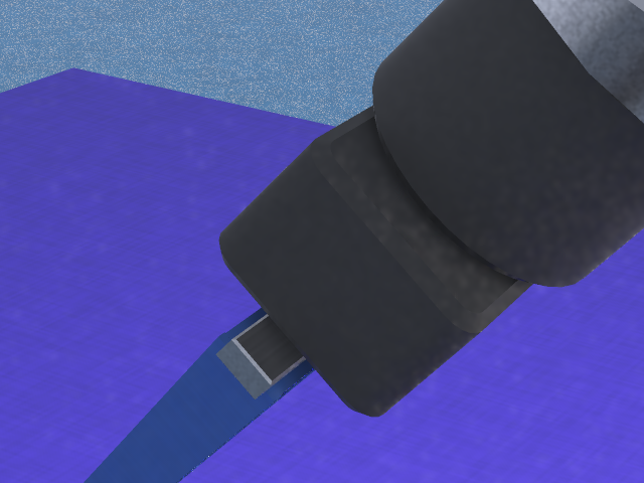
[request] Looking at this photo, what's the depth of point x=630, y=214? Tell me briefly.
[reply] Roughly 36cm from the viewpoint.
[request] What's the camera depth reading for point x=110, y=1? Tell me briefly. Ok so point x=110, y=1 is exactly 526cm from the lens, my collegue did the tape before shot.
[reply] The camera is 526cm from point x=110, y=1.
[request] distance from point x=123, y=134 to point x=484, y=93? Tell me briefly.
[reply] Straight line: 122cm.
